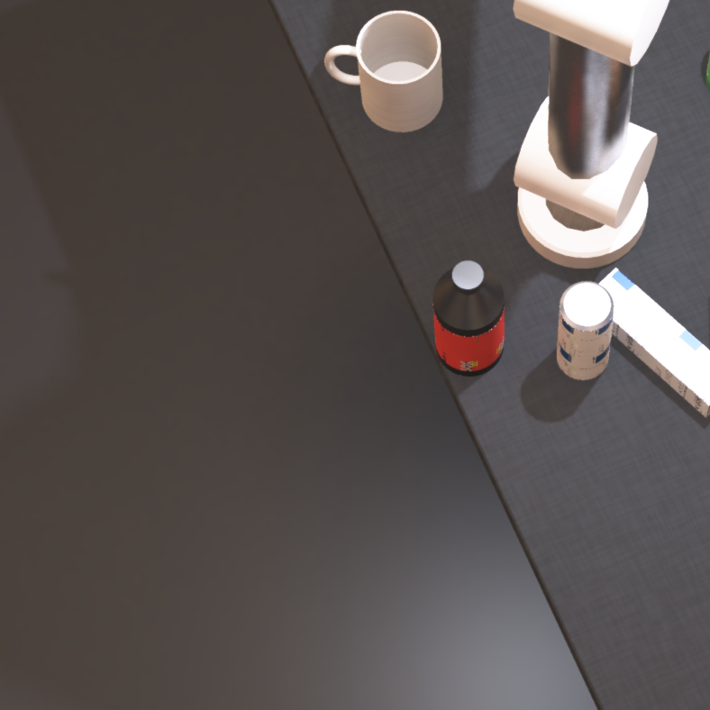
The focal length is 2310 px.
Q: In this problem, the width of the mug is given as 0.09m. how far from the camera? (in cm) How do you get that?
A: True size = 9.0 cm (your figure)
Endpoints: (362, 98), (440, 42)
Size in pixels = √((440 − 362)² + (98 − 42)²) = 96 px
Depth = focal length × true size ÷ size in pixels = 2310 × 9.0 ÷ 96 = 216.6 cm
